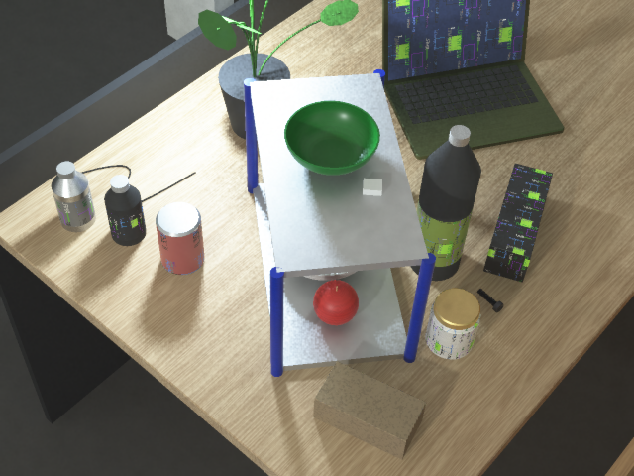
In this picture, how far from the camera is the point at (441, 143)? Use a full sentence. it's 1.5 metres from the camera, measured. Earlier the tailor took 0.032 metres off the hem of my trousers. The z-distance from the camera to the point at (441, 143) is 1.5 metres.
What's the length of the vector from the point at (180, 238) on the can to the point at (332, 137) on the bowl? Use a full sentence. Going straight from the point at (180, 238) on the can to the point at (332, 137) on the bowl covers 0.24 metres.
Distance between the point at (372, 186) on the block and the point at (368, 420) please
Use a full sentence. The 3D distance between the point at (372, 186) on the block and the point at (368, 420) comes to 0.28 metres.
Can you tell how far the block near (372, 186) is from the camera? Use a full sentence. The block near (372, 186) sits 1.16 metres from the camera.
